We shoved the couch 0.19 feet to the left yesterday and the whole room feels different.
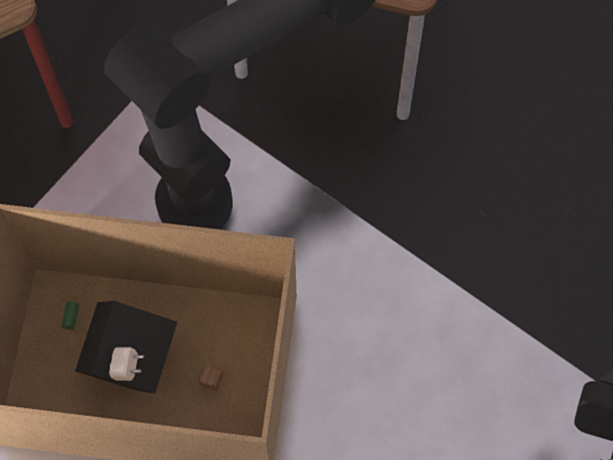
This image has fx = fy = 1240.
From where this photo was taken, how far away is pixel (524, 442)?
Depth: 5.5 feet.
